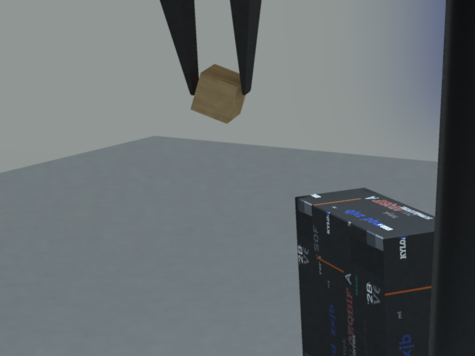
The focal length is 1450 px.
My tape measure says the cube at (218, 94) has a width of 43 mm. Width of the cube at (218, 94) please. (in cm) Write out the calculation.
True size ≈ 4.3 cm (given)
Answer: 4.3 cm
